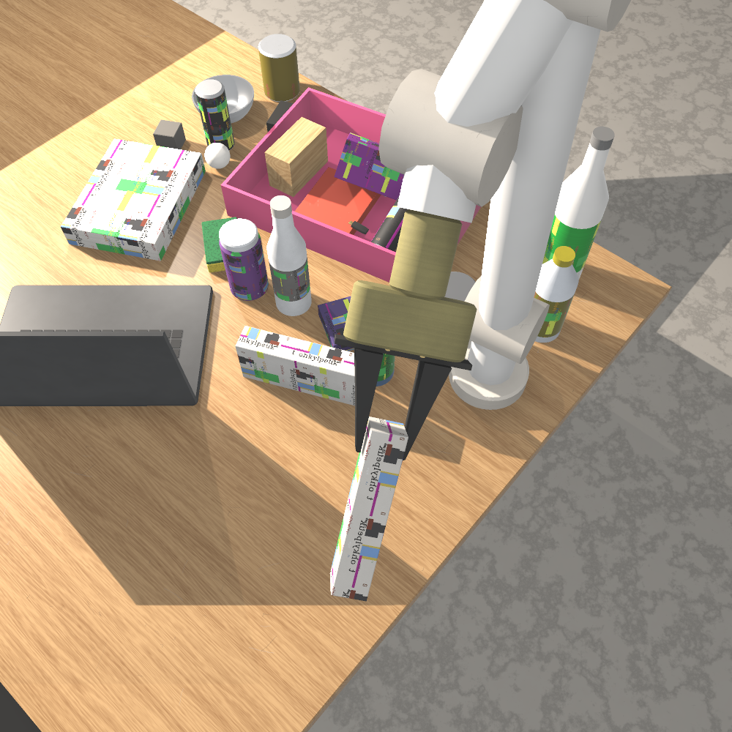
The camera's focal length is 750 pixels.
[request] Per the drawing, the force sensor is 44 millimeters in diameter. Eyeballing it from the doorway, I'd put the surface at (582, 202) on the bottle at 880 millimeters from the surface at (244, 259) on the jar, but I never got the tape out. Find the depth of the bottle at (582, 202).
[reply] 1117 millimeters
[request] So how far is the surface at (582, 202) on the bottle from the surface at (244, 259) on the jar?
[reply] 520 millimeters
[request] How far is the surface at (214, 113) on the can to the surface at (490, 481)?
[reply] 831 millimeters
